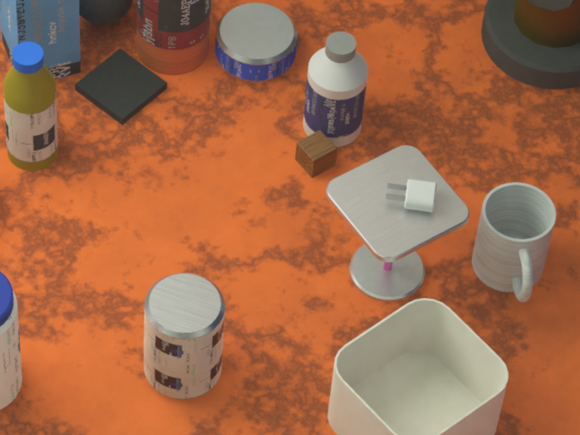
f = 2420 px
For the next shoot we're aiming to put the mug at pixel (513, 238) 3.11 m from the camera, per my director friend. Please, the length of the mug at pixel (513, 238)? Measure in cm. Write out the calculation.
Depth ≈ 234.9 cm
Opposite edges: (499, 291), (525, 184)
Size in the image = √((525 − 499)² + (291 − 184)²) = 110 px
True size = depth × size in the image / focal length = 234.9 × 110 / 2420 = 10.7 cm
